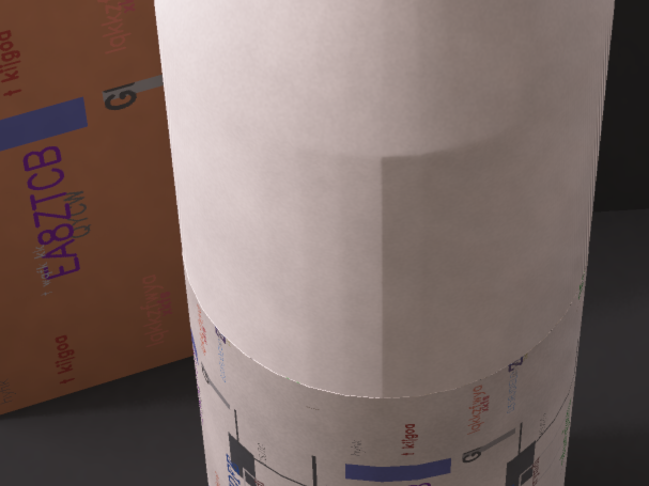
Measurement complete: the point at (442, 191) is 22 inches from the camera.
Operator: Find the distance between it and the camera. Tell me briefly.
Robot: Depth: 22 inches.
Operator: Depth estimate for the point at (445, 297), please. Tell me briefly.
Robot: Depth: 23.3 inches.
